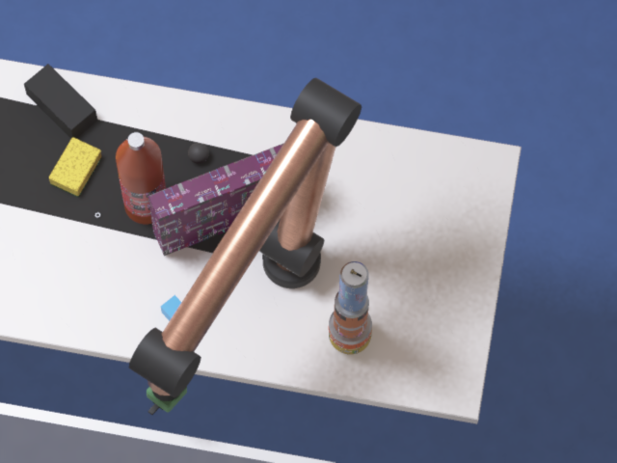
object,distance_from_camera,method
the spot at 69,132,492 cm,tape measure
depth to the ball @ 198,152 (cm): 489
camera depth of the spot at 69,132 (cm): 492
